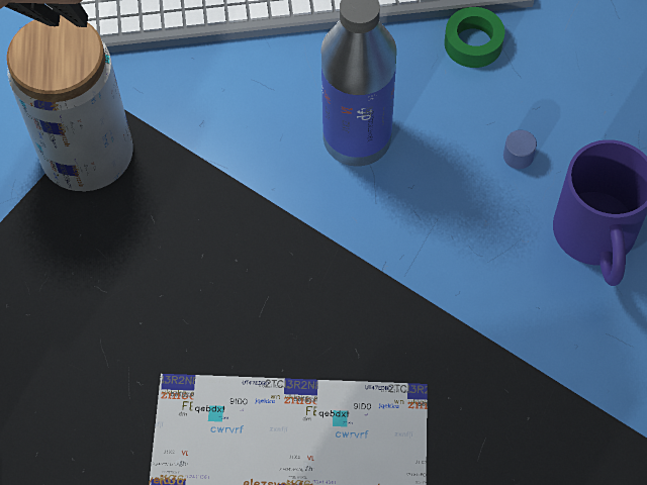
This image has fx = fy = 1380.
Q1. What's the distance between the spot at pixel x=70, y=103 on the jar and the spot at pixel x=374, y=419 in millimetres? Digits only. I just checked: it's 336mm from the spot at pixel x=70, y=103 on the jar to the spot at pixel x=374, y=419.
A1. 336

